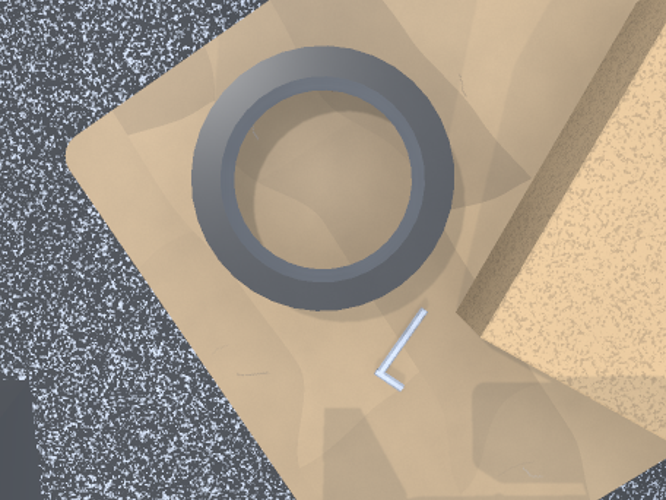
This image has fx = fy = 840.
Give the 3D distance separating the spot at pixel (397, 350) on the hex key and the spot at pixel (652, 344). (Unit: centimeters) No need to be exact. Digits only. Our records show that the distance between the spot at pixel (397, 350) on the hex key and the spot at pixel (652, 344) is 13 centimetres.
13
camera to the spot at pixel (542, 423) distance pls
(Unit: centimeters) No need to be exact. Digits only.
46
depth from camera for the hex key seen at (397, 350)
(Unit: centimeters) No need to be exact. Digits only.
45
